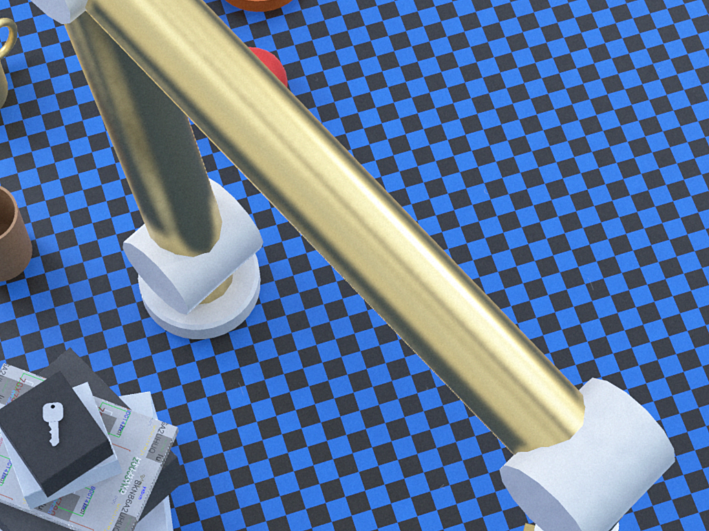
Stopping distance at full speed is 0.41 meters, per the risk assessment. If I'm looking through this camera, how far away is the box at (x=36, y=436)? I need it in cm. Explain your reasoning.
Real size ≈ 7.4 cm
Opposite edges: (19, 456), (87, 410)
Size in the image = sqrt((87 - 19)^2 + (456 - 410)^2) = 82 px
Focal length ≈ 1970 px
Distance = focal length * real size / size in the image = 1970 * 7.4 / 82 = 177.8 cm
